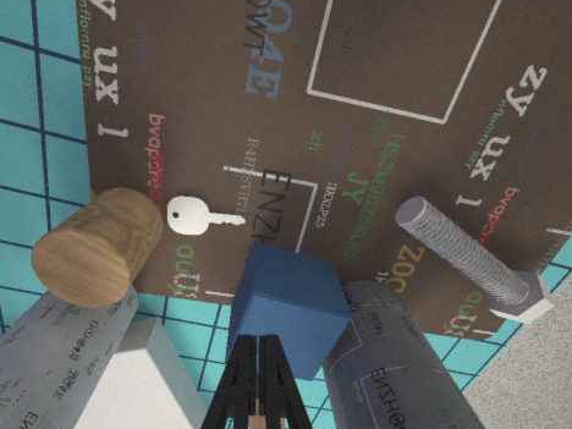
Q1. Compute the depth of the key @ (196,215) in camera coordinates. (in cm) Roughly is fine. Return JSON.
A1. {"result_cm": 18}

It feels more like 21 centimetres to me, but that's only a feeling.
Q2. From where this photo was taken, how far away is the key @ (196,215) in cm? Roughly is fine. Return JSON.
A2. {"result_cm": 18}

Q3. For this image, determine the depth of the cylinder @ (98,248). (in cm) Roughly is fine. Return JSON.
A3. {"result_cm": 12}

